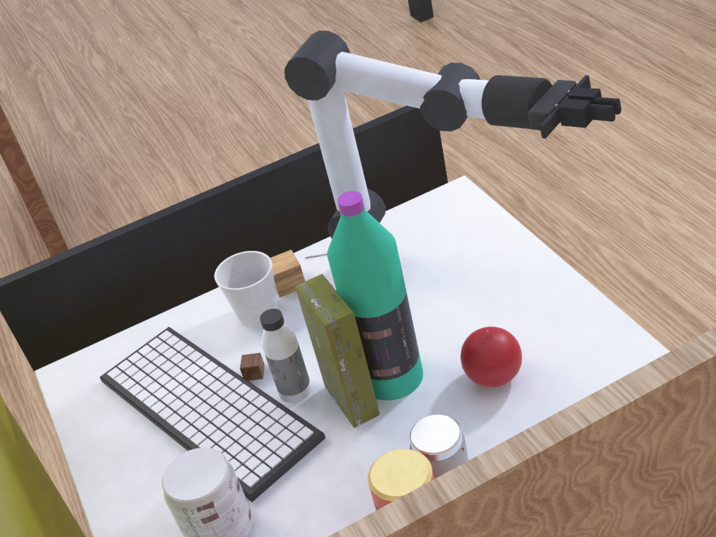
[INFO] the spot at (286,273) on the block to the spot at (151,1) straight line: 2.91 m
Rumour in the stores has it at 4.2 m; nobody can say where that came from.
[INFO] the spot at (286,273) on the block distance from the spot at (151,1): 2.91 m
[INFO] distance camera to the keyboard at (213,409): 1.41 m
